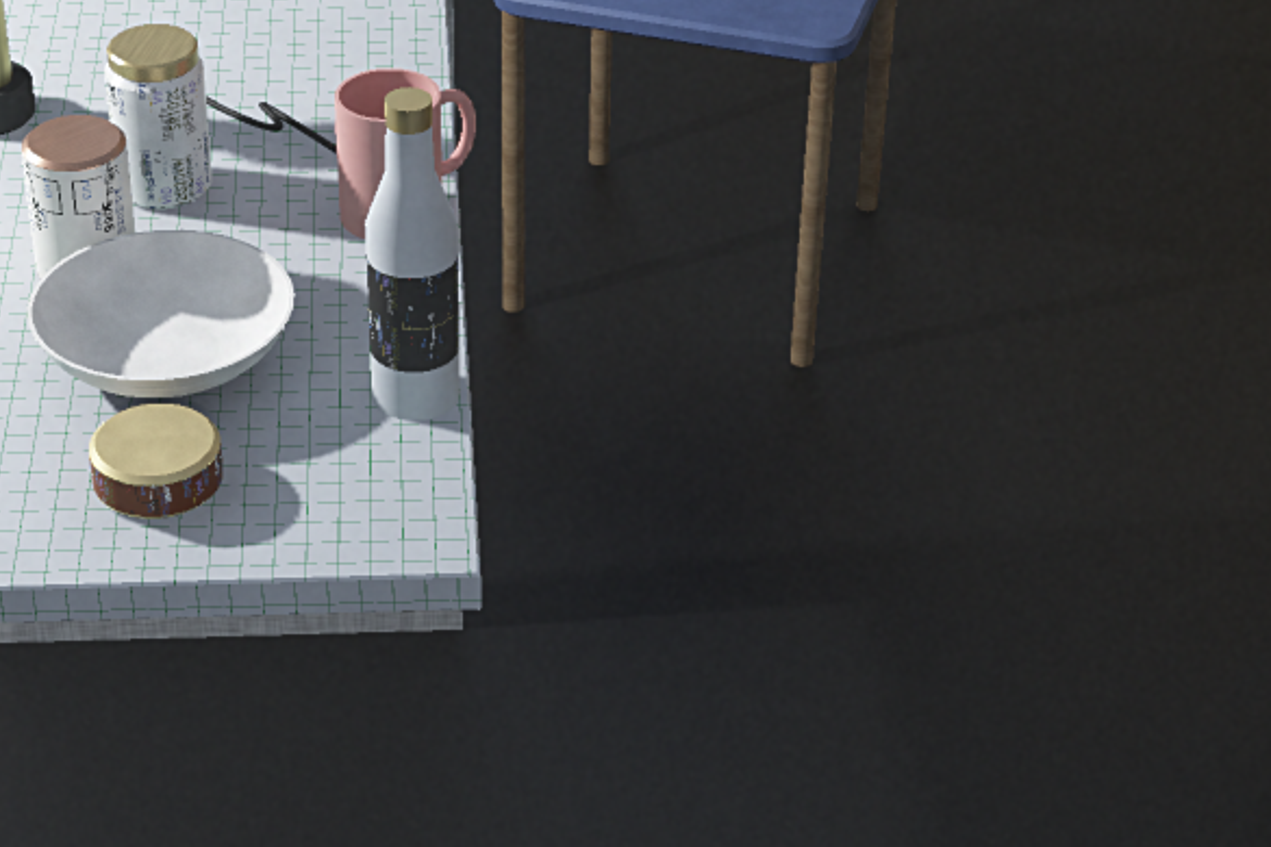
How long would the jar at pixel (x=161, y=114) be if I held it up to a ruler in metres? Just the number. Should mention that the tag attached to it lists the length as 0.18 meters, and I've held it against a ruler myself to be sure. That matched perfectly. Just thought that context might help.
0.18
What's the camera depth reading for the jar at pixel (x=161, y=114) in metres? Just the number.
2.56
